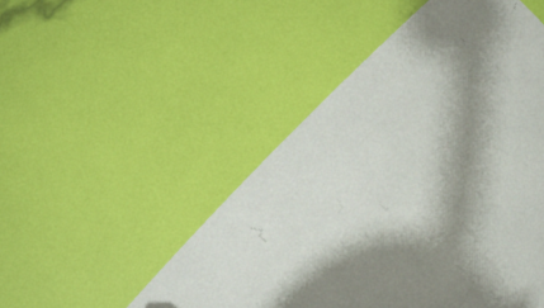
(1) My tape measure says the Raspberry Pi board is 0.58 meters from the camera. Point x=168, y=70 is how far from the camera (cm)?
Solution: 15.9
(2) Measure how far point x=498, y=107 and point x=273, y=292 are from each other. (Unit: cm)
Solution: 12
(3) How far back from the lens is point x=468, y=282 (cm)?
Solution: 14.6
